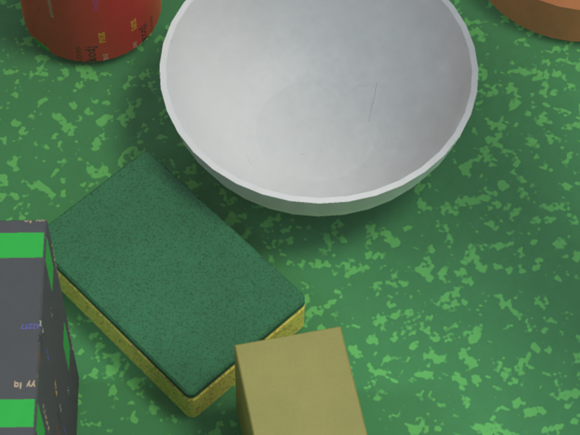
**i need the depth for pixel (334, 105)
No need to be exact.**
93 cm

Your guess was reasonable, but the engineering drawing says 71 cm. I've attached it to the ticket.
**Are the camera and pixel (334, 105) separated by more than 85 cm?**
Nope

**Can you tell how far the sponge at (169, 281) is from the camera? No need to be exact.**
65 cm

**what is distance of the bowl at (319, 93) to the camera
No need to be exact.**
71 cm

